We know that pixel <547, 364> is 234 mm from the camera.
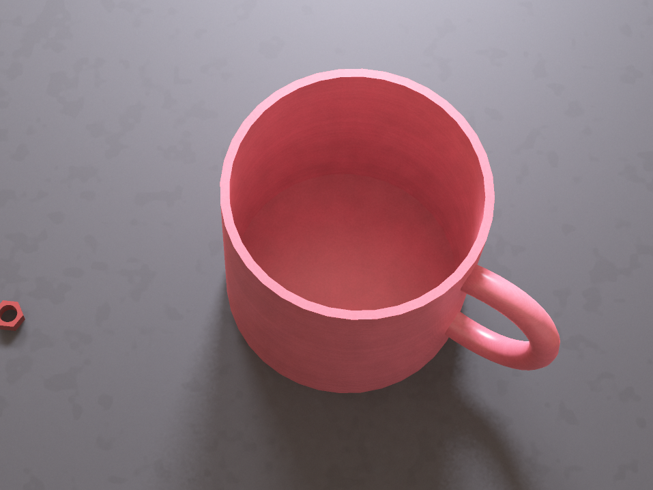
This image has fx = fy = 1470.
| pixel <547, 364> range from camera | 234 mm. |
